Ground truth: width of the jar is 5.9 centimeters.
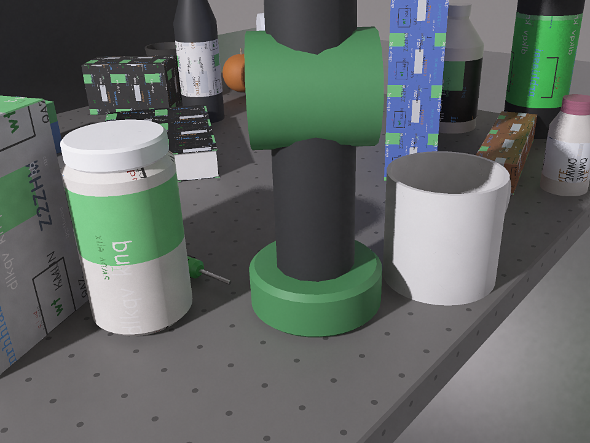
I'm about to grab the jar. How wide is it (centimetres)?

5.9 centimeters

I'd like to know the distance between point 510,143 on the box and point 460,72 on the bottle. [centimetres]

12.8 centimeters

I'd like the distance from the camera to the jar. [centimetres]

32 centimeters

